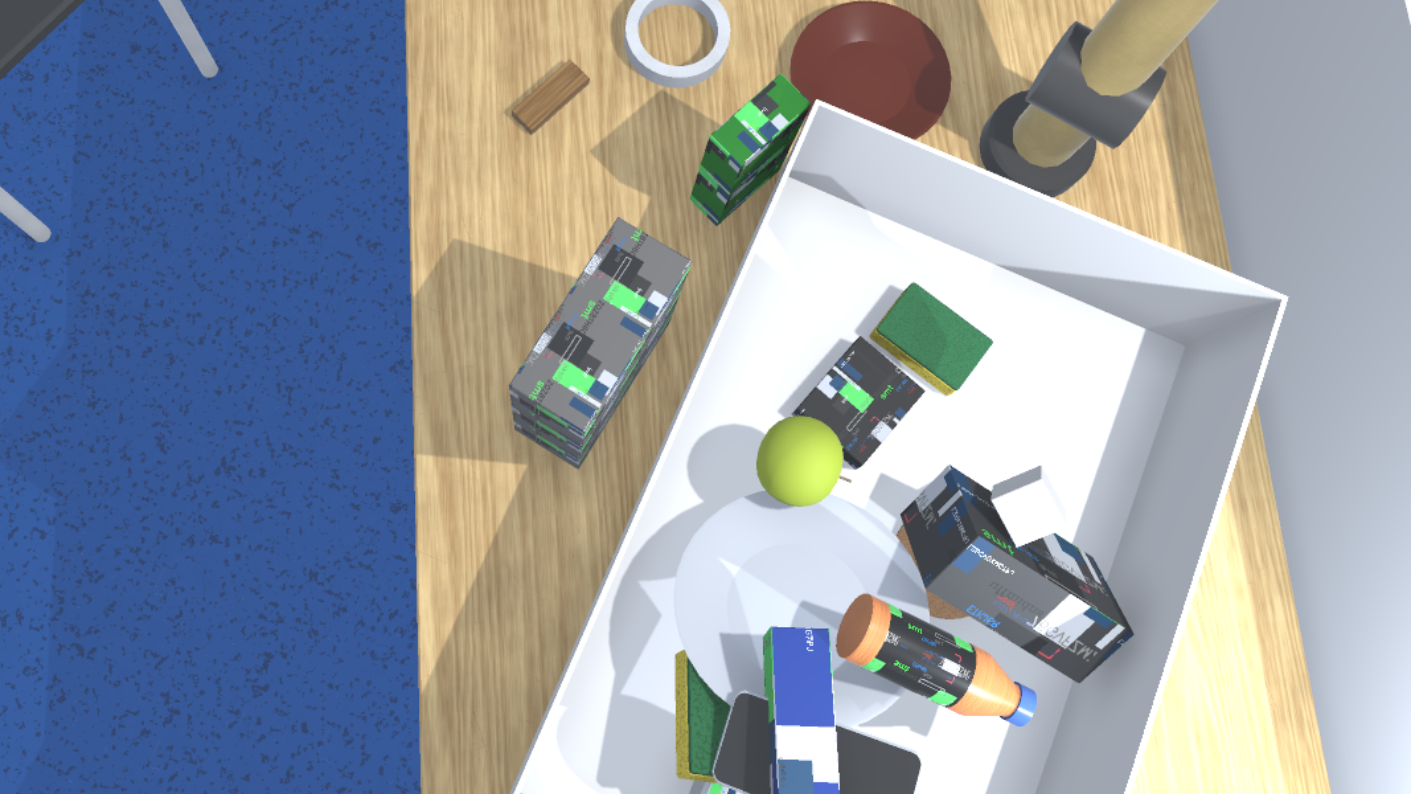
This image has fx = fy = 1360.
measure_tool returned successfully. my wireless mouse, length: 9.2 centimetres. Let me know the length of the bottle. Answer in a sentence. The overall length of the bottle works out to 15.7 centimetres.
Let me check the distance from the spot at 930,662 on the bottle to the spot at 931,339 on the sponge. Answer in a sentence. In the real scene, the spot at 930,662 on the bottle and the spot at 931,339 on the sponge are separated by 30.4 centimetres, point to point.
